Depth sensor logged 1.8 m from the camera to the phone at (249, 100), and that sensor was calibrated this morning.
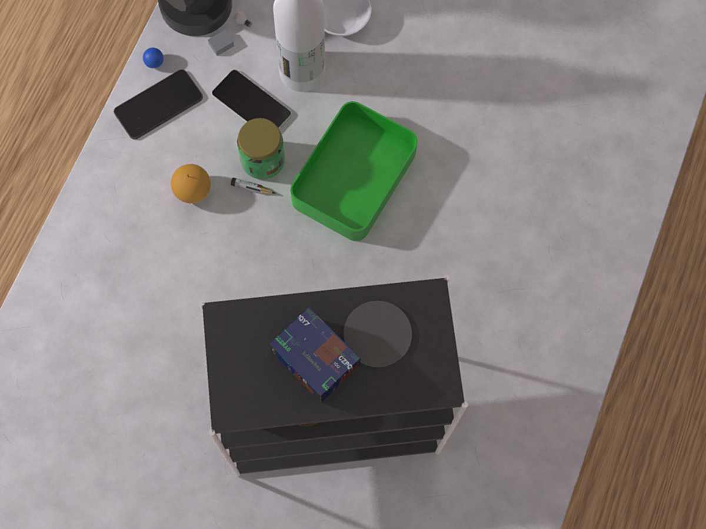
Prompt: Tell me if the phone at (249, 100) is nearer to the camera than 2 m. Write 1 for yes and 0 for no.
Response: 1

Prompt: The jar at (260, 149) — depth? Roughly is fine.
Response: That's 1.7 m.

